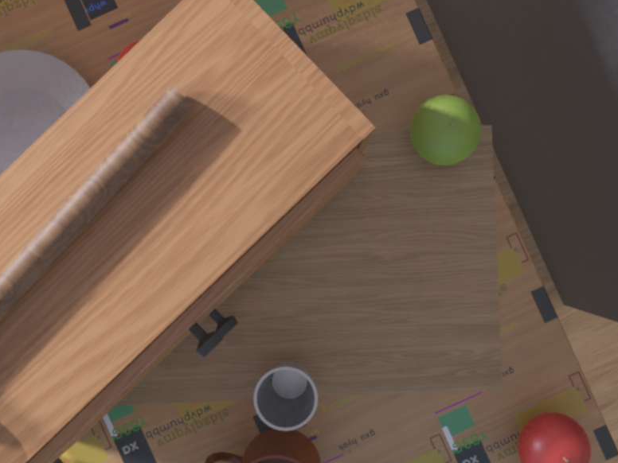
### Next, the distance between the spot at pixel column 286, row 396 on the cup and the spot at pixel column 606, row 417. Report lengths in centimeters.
115.7 centimeters

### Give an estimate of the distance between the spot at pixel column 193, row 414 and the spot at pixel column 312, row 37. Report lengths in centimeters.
45.2 centimeters

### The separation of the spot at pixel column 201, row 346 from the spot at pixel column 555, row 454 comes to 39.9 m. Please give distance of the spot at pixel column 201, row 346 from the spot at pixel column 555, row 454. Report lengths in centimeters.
39.9 m can't be right. It looks like about 39.9 centimeters.

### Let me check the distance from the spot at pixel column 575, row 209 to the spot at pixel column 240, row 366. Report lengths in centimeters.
78 centimeters

